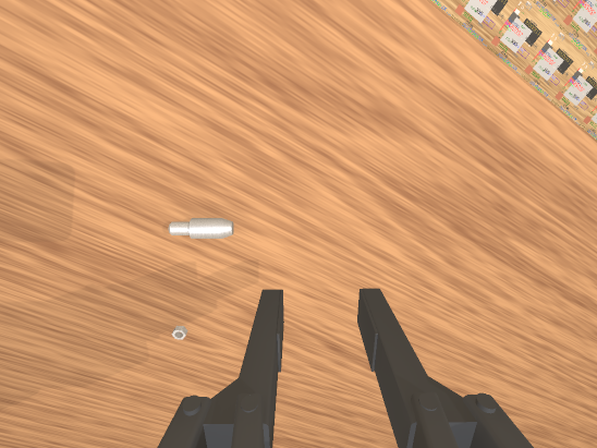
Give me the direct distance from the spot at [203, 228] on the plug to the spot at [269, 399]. approximately 124 millimetres
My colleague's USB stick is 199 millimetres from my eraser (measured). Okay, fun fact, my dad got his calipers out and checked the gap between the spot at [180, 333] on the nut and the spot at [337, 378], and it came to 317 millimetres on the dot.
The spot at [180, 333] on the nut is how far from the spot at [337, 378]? 317 millimetres
